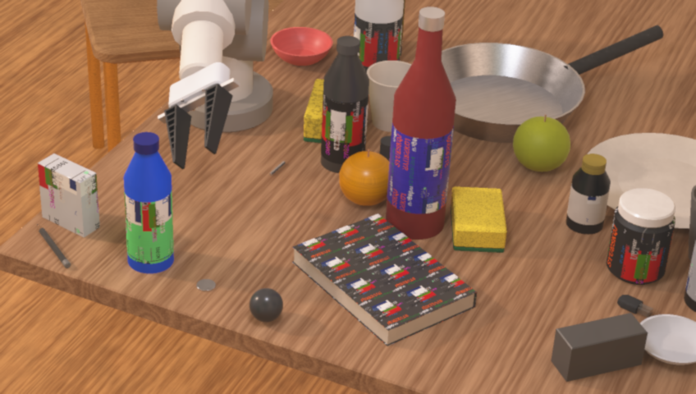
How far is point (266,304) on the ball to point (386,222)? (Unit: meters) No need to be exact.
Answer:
0.2 m
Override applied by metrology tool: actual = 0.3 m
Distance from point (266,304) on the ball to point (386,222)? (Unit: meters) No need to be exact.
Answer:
0.3 m
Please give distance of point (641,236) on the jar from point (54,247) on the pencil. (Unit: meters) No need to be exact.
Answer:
0.9 m
